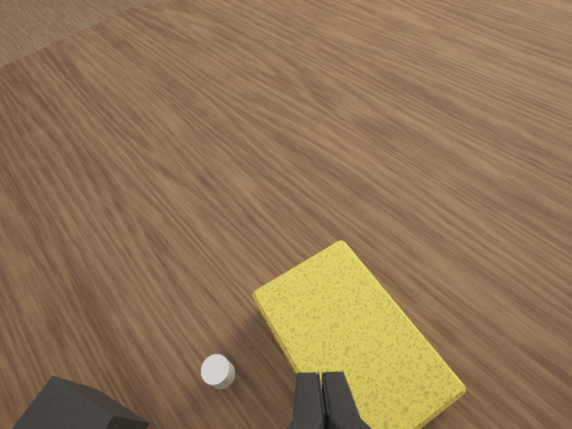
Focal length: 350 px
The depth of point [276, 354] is 23.5 centimetres.
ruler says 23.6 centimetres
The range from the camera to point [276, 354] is 23.6 centimetres.
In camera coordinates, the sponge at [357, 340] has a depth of 20.6 centimetres.
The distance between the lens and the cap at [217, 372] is 21.6 centimetres.
